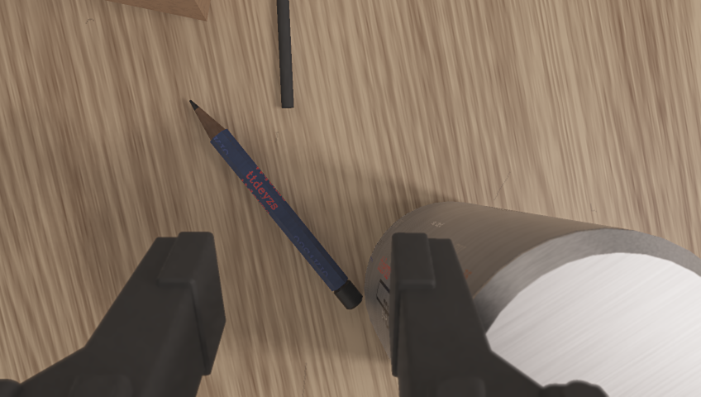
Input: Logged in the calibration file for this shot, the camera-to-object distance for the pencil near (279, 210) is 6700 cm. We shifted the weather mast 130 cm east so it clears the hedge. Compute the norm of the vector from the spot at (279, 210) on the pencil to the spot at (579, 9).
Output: 14.1 cm
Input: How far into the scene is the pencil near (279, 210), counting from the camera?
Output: 6700 cm can't be right. It looks like about 21.5 cm.
